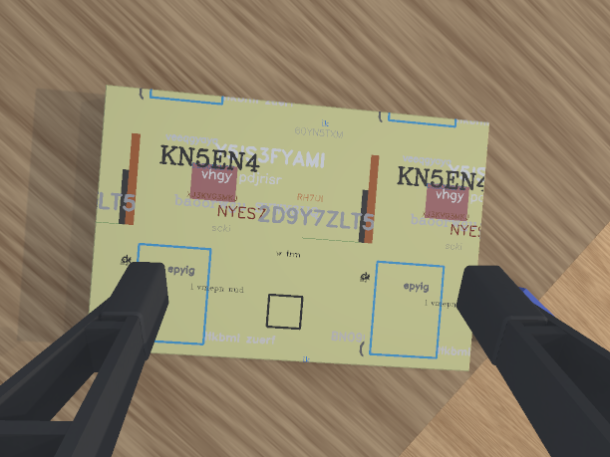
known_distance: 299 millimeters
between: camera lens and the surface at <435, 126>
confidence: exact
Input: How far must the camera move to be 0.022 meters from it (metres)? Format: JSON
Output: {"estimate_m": 0.277}
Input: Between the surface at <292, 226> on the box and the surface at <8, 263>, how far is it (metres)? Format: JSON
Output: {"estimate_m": 0.193}
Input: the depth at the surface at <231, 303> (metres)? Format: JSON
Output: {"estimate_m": 0.28}
